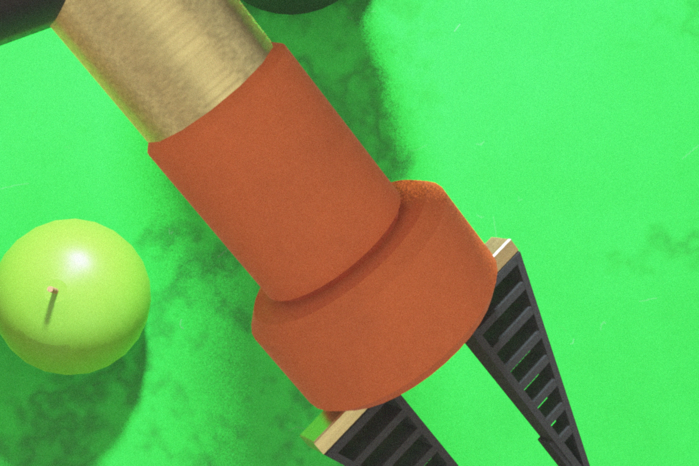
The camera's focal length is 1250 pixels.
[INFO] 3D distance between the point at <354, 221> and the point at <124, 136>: 0.251 m.
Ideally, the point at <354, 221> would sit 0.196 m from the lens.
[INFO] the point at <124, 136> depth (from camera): 0.602 m.
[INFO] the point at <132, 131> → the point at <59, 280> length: 0.102 m.
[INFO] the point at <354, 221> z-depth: 0.38 m.
